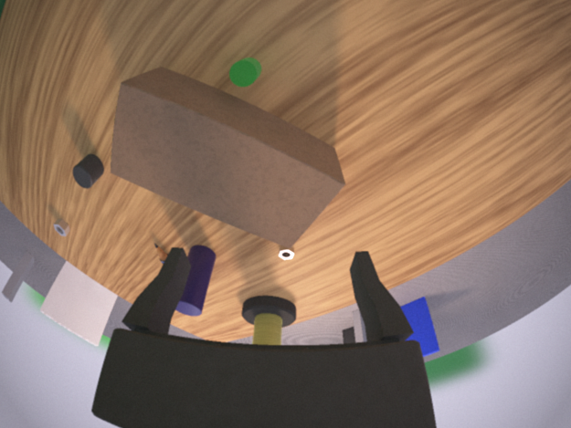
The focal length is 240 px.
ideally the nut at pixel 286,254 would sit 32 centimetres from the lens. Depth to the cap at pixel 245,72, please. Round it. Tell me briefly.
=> It's 14 centimetres away.
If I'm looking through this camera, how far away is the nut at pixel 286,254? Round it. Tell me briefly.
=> Its depth is about 28 centimetres.
